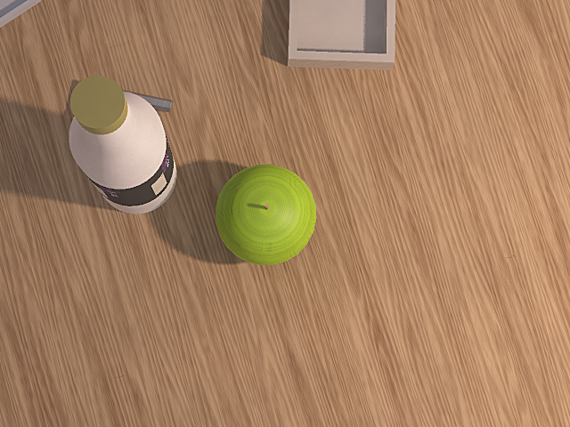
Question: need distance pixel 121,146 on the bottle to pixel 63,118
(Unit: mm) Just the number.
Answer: 196

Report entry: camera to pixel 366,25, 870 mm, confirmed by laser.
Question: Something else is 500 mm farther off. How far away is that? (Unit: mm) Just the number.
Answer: 1370

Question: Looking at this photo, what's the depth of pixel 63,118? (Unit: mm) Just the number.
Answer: 855

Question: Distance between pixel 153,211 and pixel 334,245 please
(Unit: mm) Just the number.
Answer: 138

